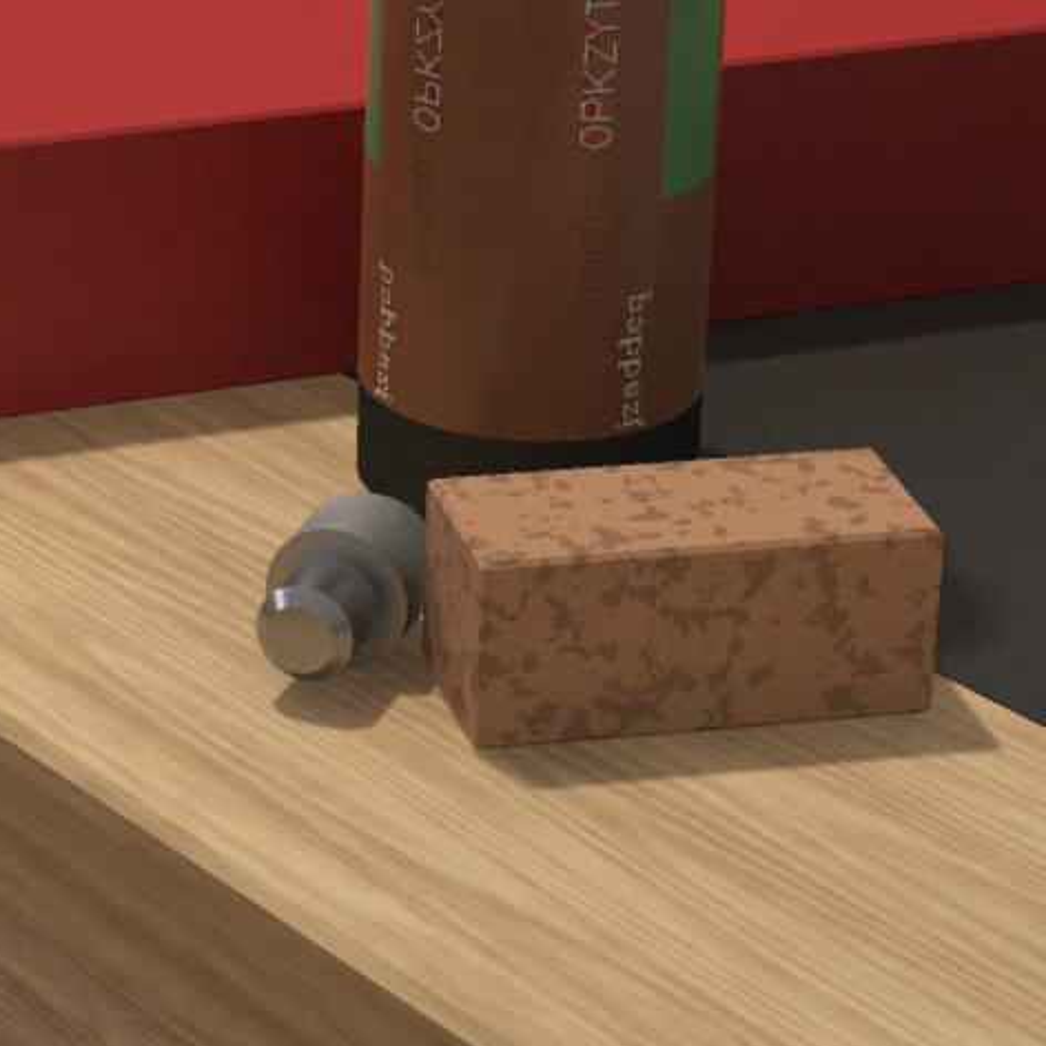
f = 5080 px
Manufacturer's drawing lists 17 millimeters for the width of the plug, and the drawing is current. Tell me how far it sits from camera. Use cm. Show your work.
True size: about 1.7 cm (your figure)
Edges: (291, 539), (400, 640)
Size in the image = sqrt((400 - 291)^2 + (640 - 539)^2) = 149 px
Depth = focal length * true size / size in the image = 5080 * 1.7 / 149 = 58.0 cm
